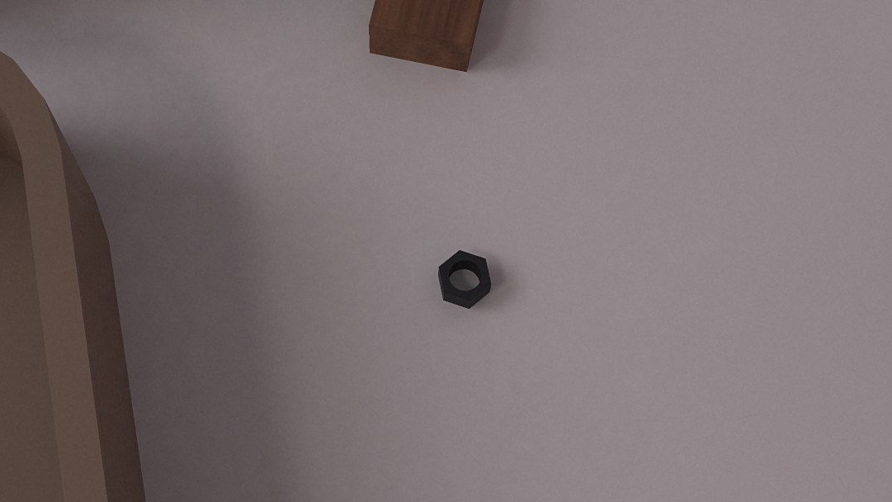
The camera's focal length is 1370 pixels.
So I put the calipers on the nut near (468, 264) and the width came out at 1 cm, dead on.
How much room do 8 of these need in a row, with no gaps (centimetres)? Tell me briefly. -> Going by the figure you gave, it's 8 cm.
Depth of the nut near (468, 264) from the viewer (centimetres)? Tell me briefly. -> Depth: 27.5 cm.
